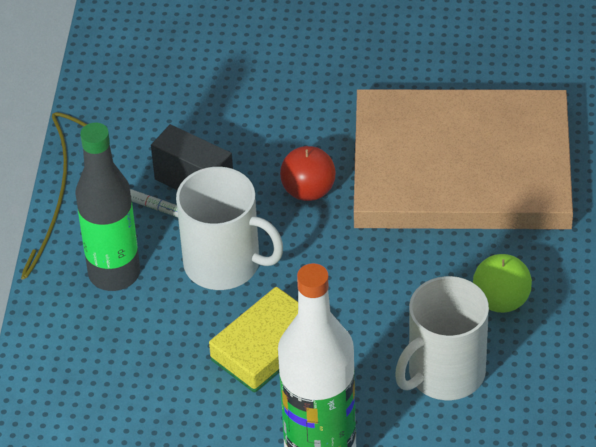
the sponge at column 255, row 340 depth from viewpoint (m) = 2.6
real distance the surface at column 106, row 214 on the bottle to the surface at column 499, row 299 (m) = 0.44
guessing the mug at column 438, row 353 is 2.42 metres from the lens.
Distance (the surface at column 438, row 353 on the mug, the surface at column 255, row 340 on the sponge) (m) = 0.21
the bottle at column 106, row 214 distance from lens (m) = 2.59
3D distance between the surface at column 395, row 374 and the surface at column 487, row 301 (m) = 0.12
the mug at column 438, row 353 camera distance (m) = 2.52
